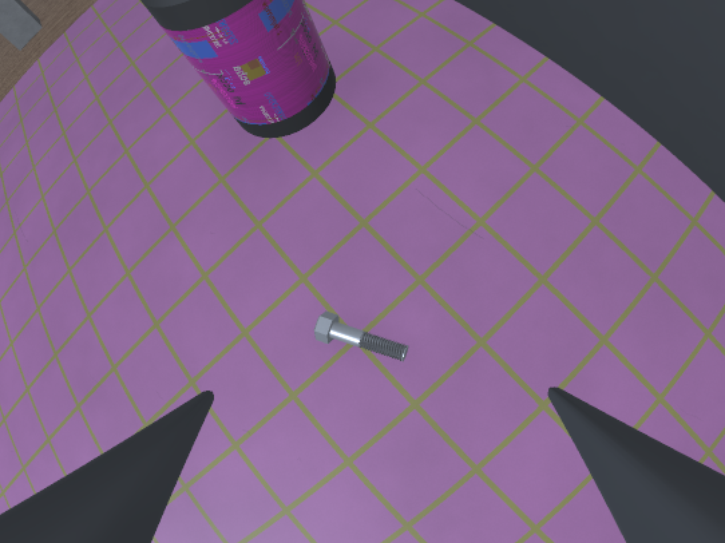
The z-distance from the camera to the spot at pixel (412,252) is 21.4 centimetres.
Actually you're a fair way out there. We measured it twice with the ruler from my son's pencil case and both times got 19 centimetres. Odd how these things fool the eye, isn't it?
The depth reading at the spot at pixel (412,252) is 19 centimetres.
